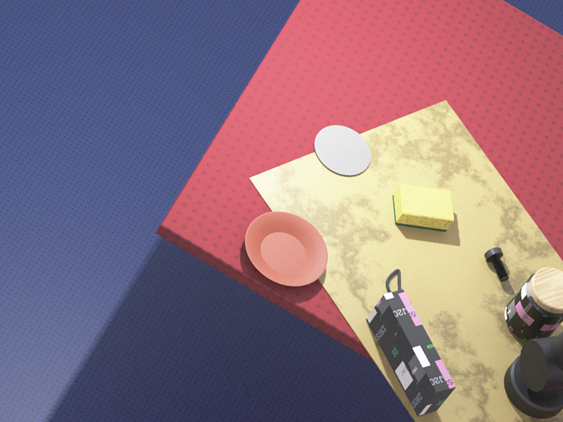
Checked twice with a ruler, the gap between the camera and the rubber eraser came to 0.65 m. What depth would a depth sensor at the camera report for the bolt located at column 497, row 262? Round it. Approximately 3.9 m
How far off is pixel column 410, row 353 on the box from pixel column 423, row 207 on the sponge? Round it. Approximately 0.3 m
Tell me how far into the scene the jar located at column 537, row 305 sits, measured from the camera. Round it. Approximately 3.8 m
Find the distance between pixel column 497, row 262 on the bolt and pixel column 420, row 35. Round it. Approximately 0.5 m
